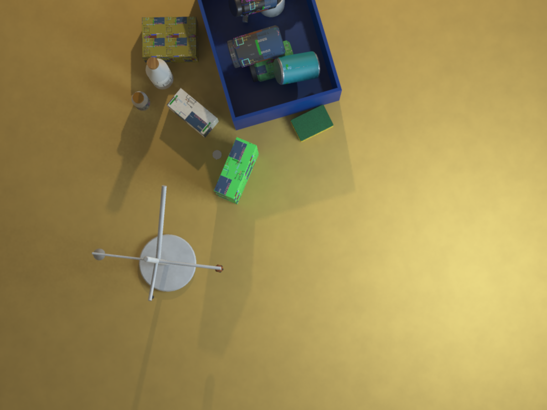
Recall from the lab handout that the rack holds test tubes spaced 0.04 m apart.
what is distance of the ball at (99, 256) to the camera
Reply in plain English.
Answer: The camera sees the ball at (99, 256) at a depth of 2.88 m.
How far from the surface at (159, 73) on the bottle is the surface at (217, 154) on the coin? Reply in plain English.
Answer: A string stretched from the surface at (217, 154) on the coin to the surface at (159, 73) on the bottle would measure 0.29 m.
